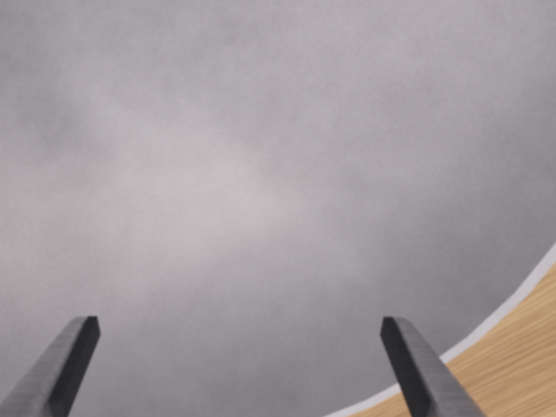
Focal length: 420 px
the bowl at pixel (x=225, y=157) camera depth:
0.125 m
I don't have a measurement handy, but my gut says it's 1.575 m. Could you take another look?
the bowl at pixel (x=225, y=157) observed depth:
0.125 m
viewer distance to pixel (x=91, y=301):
0.125 m
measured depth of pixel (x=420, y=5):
0.096 m
